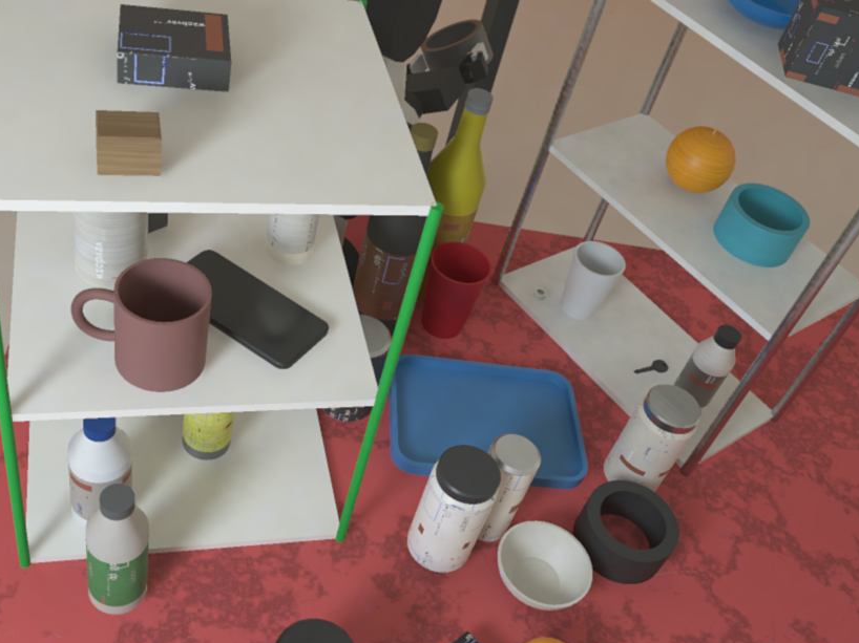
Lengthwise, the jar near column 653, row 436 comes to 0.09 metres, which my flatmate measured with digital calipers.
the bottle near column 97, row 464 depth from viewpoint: 0.68 metres
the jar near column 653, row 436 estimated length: 0.09 metres
